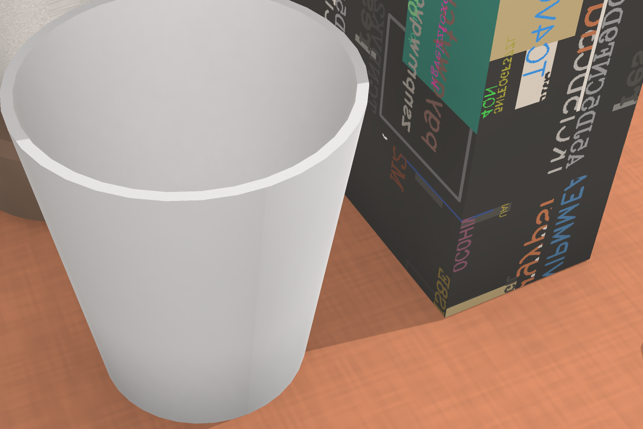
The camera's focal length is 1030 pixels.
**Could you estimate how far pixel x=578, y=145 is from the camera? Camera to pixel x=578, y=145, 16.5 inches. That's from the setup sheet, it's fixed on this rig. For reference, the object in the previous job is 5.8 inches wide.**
16.5 inches

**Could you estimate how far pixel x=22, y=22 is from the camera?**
17 inches

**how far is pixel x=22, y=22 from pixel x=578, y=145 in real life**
9.3 inches

